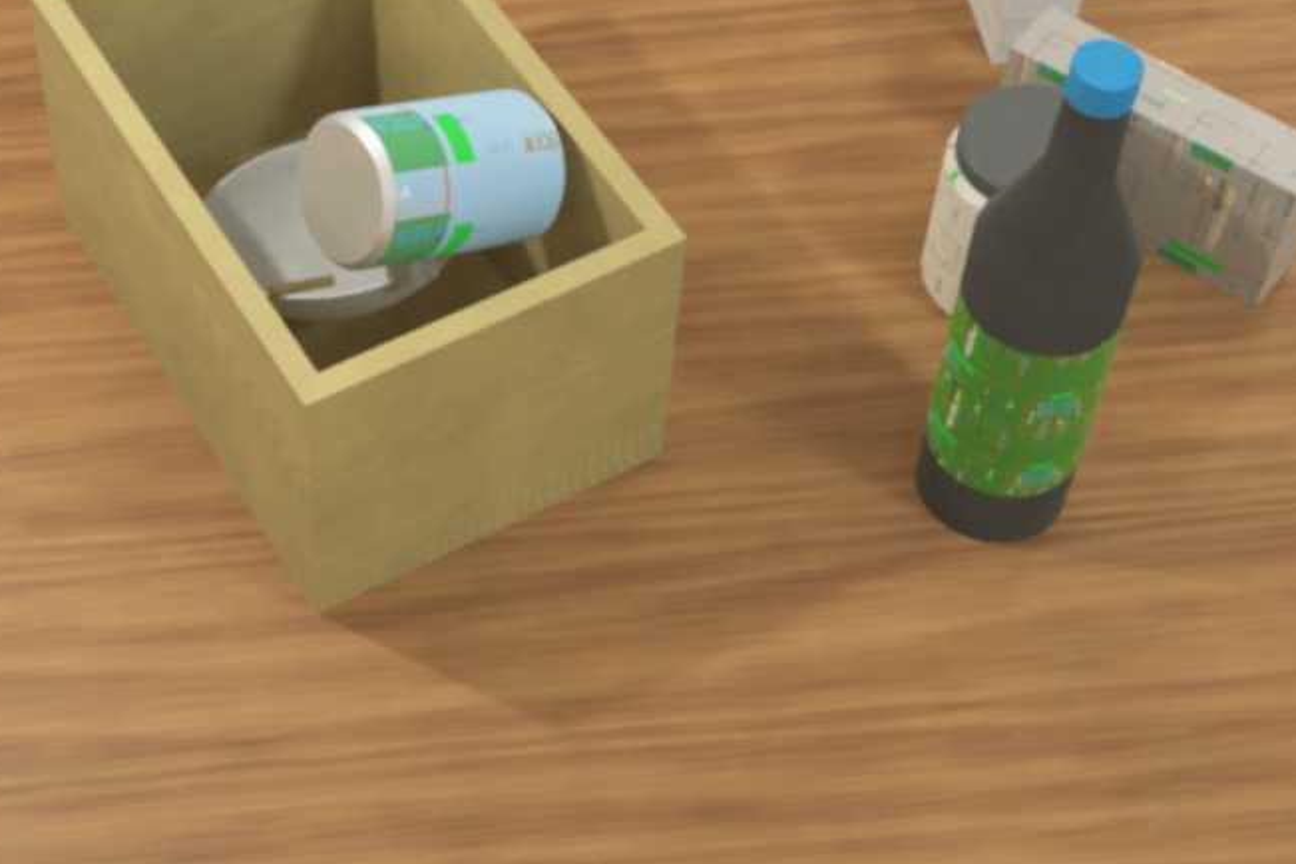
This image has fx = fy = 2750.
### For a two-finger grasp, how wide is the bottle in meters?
The physical width of the bottle comes out to 0.07 meters.

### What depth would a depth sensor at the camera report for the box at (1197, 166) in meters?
The distance between the lens and the box at (1197, 166) is 1.41 meters.

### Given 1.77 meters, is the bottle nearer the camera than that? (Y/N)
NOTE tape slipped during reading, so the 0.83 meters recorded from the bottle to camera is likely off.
Y

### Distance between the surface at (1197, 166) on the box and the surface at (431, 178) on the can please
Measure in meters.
In the real scene, the surface at (1197, 166) on the box and the surface at (431, 178) on the can are separated by 0.43 meters, point to point.

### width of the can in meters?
The true width of the can is 0.07 meters.

